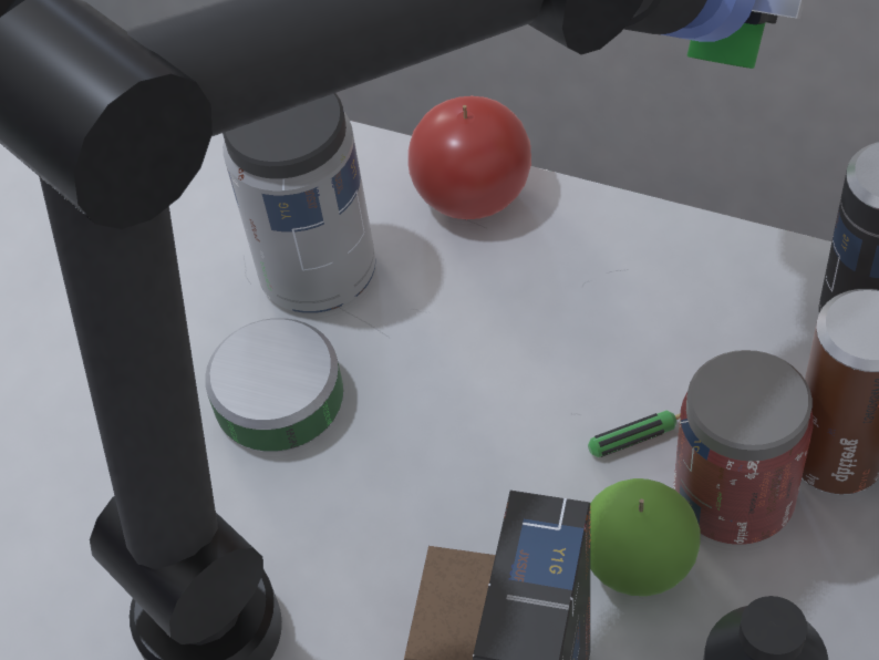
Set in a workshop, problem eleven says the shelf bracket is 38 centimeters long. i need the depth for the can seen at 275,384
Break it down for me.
Real span ≈ 8.3 cm
Opposite edges: (211, 403), (338, 366)
Span in pixels = √((338 − 211)² + (403 − 366)²) = 132 px
Focal length ≈ 1510 px
Distance = focal length × real span ÷ span in pixels = 1510 × 8.3 ÷ 132 = 94.9 cm
